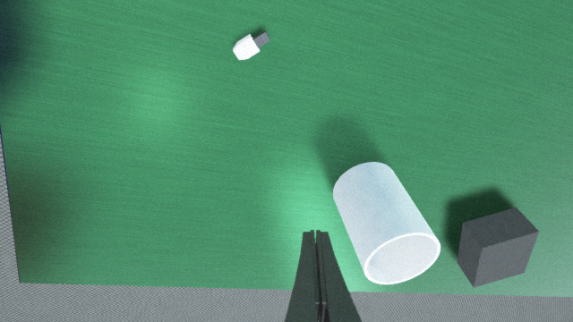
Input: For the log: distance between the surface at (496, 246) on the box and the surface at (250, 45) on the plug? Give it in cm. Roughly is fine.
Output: 41
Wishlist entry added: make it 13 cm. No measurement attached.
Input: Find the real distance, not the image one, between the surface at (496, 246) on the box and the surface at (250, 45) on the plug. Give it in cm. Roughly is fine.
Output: 41
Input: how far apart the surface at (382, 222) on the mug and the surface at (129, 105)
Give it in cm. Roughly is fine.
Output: 25
